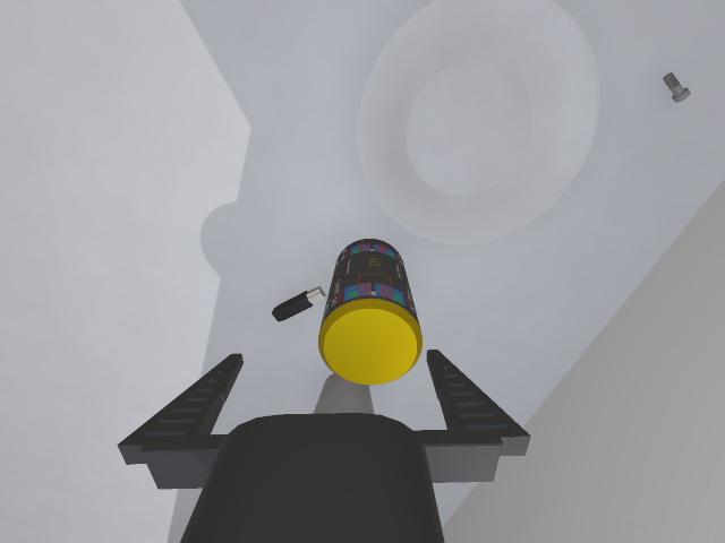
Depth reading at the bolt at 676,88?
238 mm.
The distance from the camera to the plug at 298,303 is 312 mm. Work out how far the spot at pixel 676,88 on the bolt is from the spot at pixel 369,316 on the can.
285 mm.
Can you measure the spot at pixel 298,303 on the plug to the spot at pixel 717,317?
589 mm.
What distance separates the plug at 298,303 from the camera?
312 mm.
